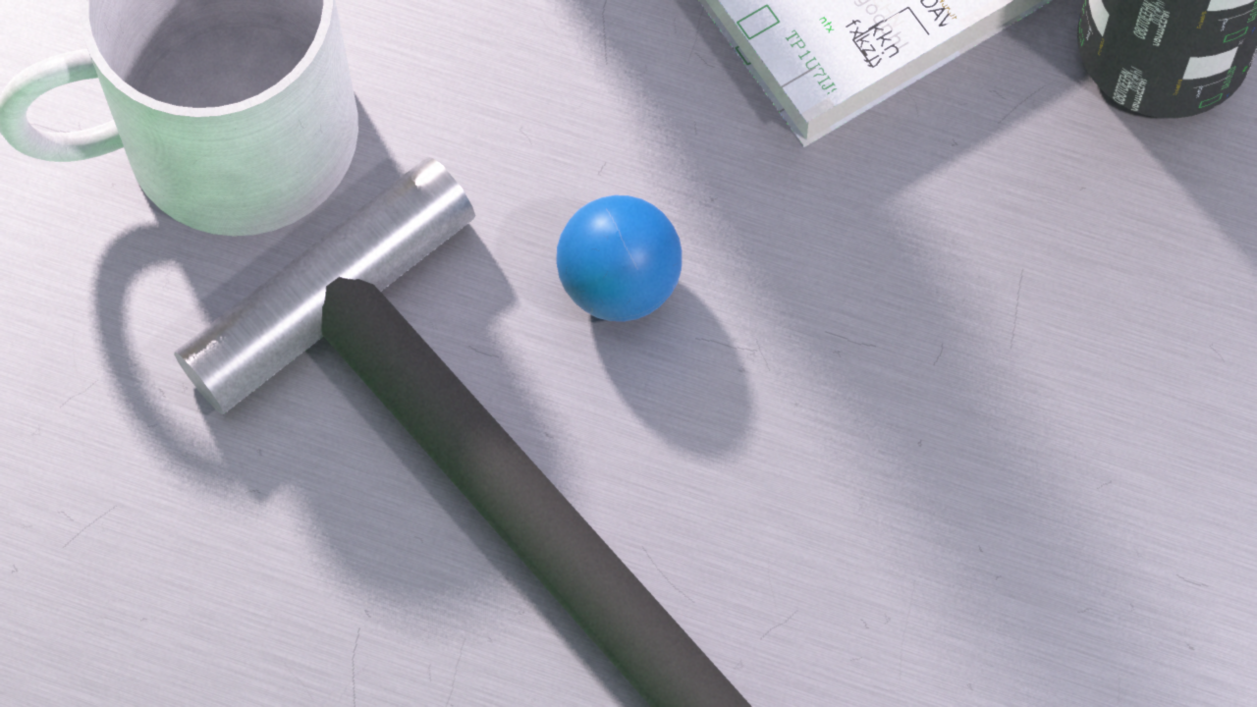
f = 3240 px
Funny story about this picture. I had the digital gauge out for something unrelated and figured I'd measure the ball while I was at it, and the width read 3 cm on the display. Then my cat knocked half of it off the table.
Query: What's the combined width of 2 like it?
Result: 6 cm
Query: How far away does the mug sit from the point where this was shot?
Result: 83 cm
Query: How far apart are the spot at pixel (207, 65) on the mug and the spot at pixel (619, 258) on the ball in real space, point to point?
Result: 13 cm
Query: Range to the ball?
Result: 78 cm
